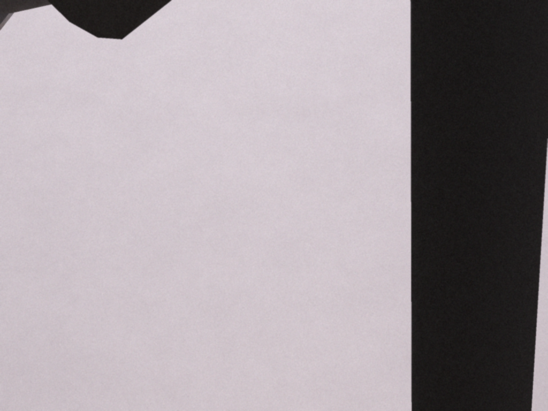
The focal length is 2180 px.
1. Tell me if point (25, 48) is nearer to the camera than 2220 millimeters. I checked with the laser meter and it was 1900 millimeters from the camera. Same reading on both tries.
Yes
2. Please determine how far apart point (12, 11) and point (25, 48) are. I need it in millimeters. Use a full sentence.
Between point (12, 11) and point (25, 48), the distance is 1130 millimeters.
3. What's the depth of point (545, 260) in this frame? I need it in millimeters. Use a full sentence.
The distance from the camera to point (545, 260) is 1703 millimeters.
